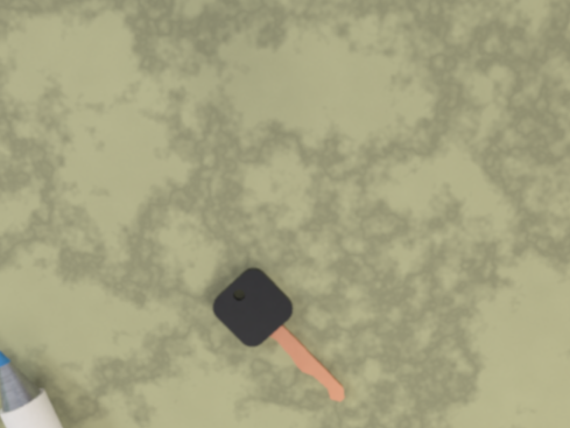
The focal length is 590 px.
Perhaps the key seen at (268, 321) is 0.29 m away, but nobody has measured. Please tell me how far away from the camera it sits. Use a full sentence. Measured from the camera, the key seen at (268, 321) is 0.198 m away.
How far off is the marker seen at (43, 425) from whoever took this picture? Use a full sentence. Measured from the camera, the marker seen at (43, 425) is 0.194 m away.
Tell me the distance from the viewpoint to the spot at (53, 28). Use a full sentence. The spot at (53, 28) sits 0.186 m from the camera.
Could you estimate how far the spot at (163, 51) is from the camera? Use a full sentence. Seen from the camera, the spot at (163, 51) lies at a depth of 0.188 m.
